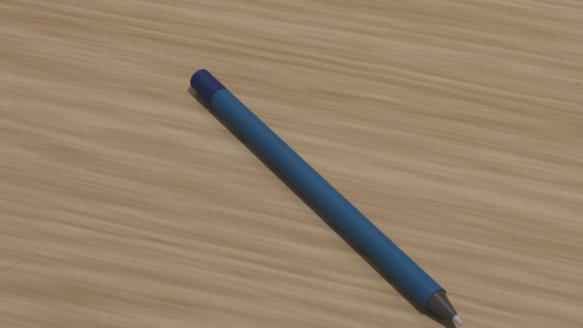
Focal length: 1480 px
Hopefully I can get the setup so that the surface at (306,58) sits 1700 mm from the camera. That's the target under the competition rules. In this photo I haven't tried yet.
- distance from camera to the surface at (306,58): 516 mm.
